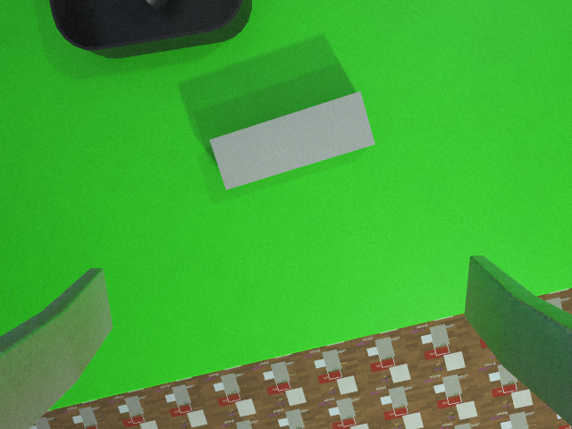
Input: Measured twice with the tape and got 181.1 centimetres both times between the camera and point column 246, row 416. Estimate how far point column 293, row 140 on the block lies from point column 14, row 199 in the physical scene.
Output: approximately 37.6 centimetres
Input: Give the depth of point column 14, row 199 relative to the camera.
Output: approximately 59.1 centimetres
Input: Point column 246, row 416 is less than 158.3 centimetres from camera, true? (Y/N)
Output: N
